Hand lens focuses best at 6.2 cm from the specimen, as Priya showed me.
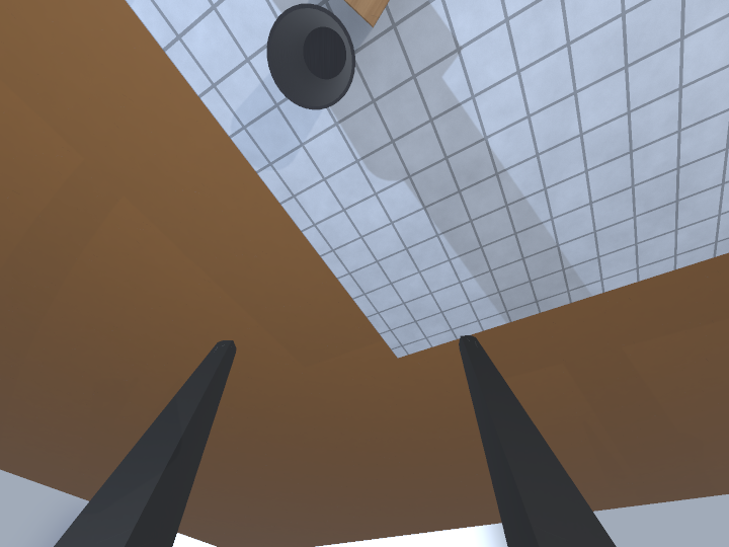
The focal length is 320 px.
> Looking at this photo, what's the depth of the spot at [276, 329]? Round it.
172 cm
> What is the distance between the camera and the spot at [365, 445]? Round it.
249 cm
